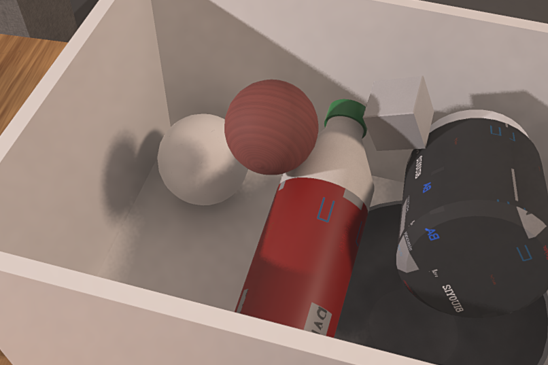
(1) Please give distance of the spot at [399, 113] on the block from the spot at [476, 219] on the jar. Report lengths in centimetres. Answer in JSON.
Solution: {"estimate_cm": 8.7}
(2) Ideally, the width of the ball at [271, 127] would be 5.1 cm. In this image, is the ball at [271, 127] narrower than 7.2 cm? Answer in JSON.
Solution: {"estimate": true}
